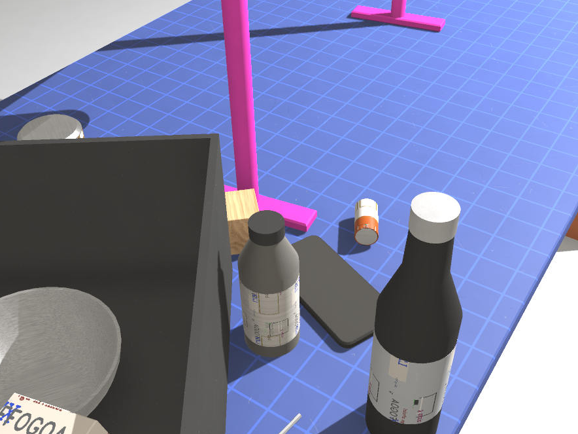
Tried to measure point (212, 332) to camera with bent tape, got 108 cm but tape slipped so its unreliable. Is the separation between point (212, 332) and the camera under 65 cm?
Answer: Yep
